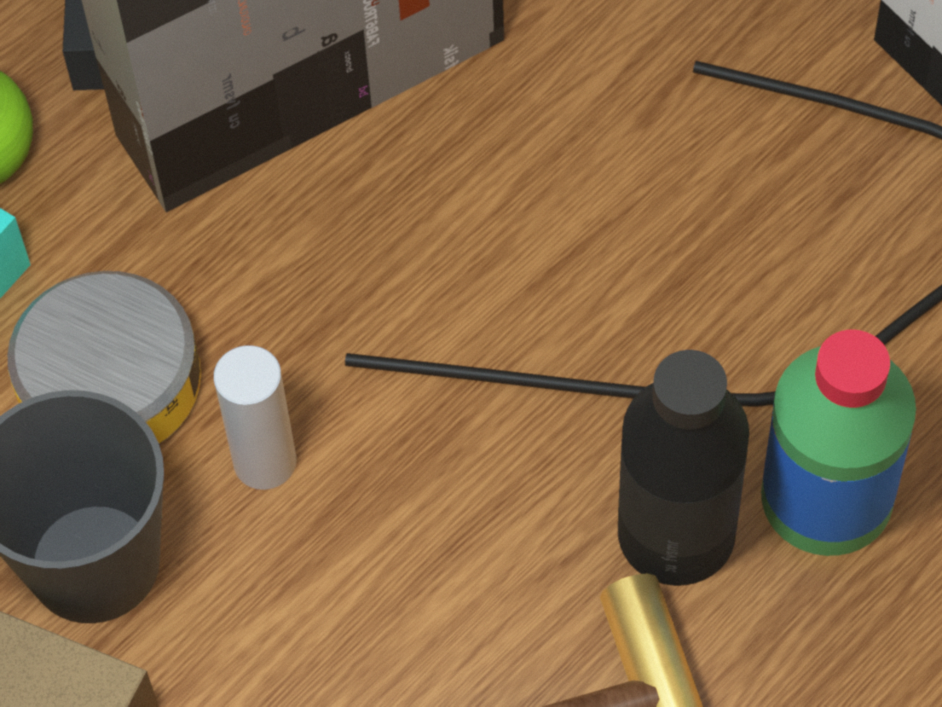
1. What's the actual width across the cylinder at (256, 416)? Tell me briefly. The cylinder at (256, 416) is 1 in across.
It's 1 in, as stated.
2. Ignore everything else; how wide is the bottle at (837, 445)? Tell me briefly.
2.1 in
